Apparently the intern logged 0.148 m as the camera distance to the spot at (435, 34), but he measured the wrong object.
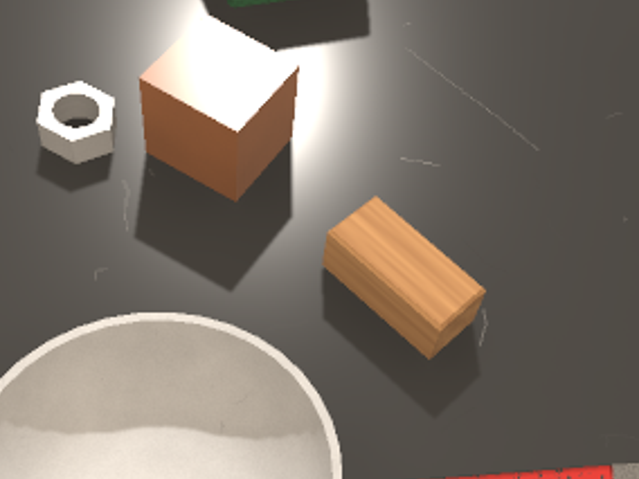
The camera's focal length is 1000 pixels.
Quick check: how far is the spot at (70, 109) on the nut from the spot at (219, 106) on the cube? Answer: approx 0.071 m
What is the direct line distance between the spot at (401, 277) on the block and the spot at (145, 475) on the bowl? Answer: Looks like 0.109 m.
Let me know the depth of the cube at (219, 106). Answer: I'd say 0.373 m.
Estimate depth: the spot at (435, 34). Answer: Roughly 0.465 m.
